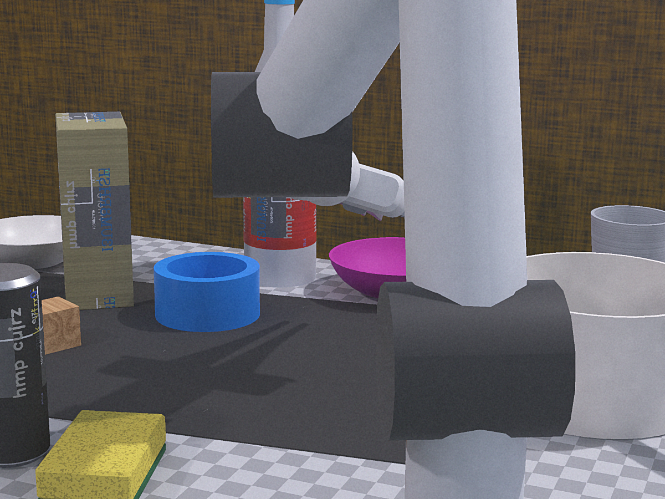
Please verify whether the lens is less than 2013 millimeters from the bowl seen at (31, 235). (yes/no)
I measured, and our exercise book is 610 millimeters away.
yes
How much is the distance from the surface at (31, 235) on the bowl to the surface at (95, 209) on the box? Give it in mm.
Measured point to point, the surface at (31, 235) on the bowl and the surface at (95, 209) on the box are 251 millimeters apart.
